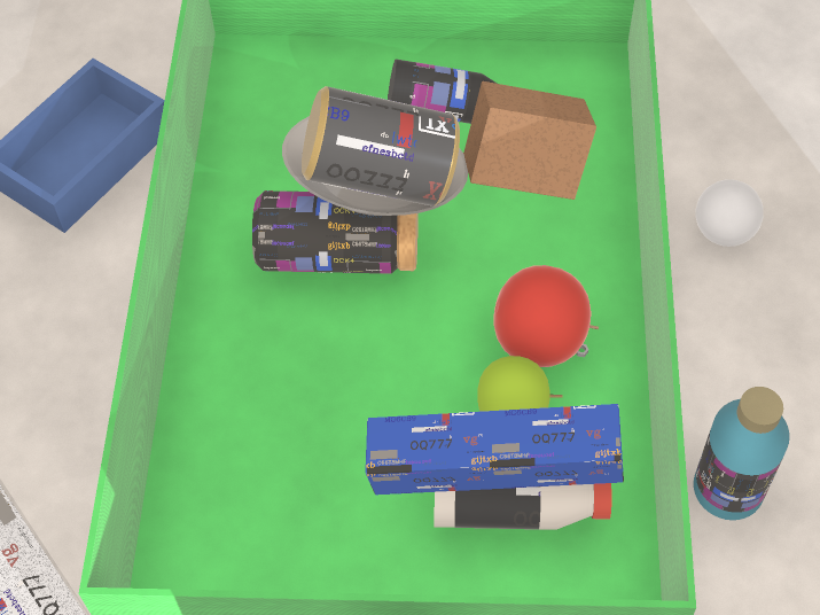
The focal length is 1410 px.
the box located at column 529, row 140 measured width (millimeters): 98
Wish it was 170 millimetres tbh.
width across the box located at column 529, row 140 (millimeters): 98
